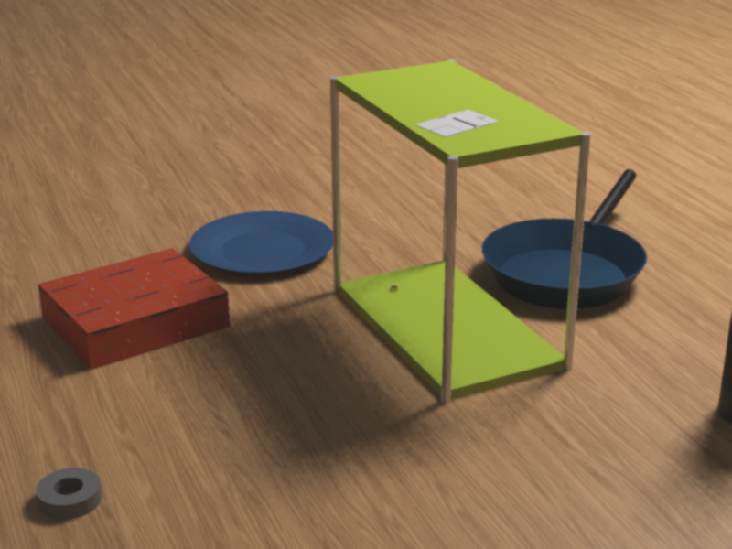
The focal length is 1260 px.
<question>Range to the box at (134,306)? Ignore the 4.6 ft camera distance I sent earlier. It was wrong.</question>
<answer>About 5.5 ft.</answer>
